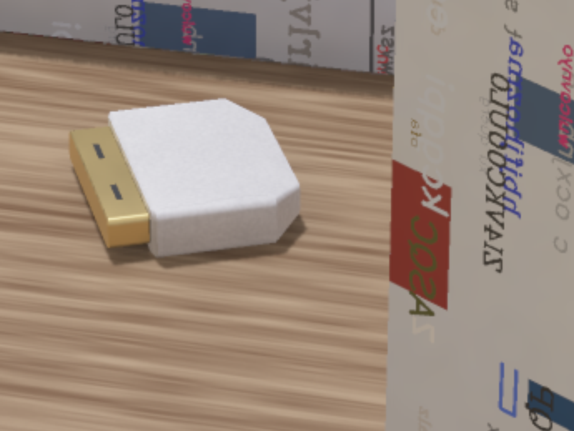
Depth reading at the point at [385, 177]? Roughly 64.3 cm from the viewpoint.
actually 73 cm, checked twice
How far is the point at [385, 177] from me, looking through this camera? It's 73 cm away.
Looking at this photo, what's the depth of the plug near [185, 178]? That's 70.8 cm.
